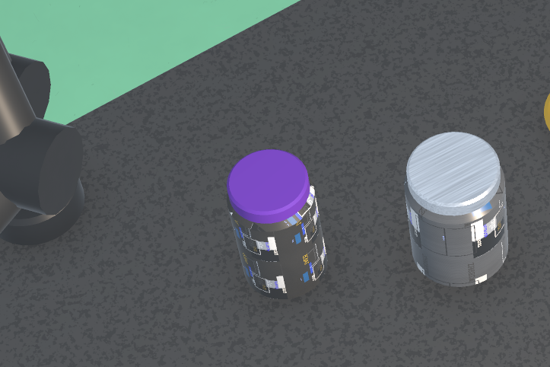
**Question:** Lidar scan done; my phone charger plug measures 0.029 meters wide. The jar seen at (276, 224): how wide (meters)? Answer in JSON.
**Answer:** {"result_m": 0.07}

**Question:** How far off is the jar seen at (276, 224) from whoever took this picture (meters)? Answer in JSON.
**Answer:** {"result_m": 1.49}

